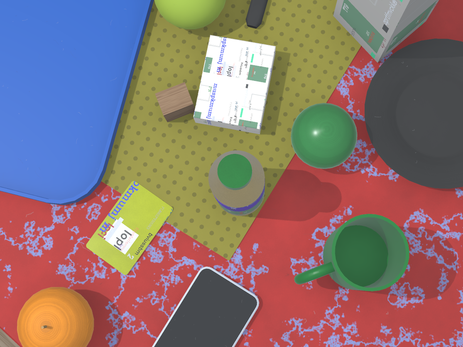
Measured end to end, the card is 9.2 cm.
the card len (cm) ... 9.2
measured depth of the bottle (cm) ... 66.6
